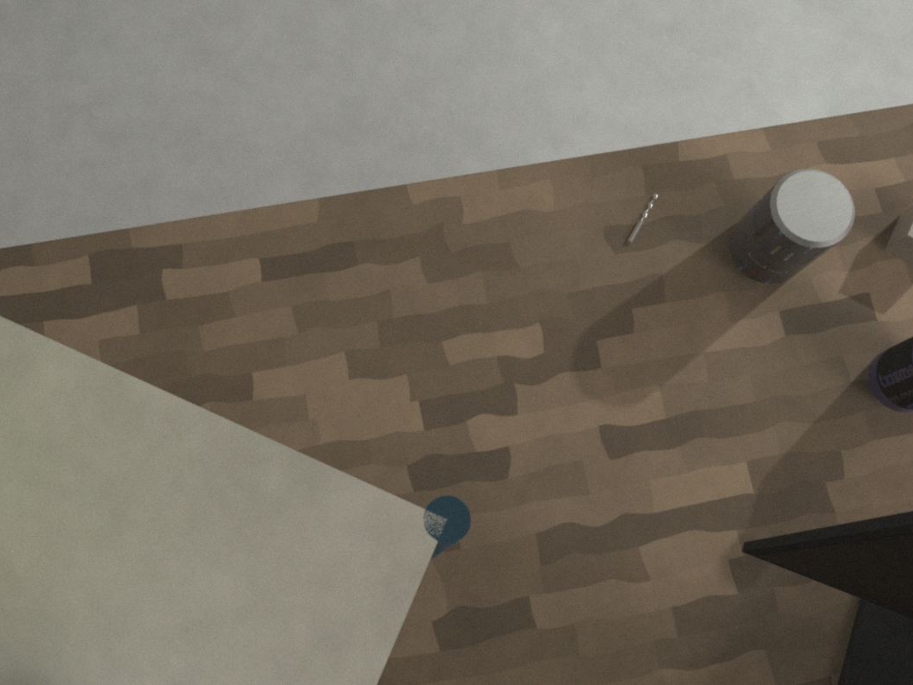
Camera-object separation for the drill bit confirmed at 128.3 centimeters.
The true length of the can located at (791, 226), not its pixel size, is 15.3 centimeters.
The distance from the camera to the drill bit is 128.3 centimeters.
